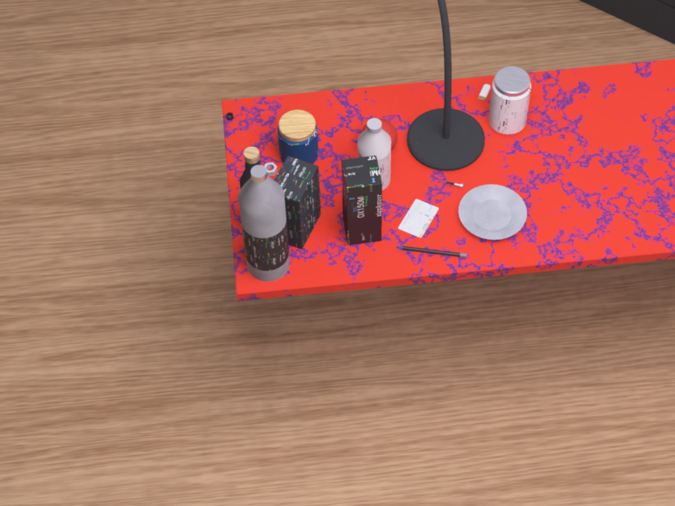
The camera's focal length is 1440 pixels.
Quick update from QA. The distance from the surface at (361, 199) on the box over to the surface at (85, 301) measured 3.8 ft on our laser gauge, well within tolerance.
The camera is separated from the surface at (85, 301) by 12.8 ft.
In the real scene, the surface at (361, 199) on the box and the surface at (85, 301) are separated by 3.8 ft, point to point.
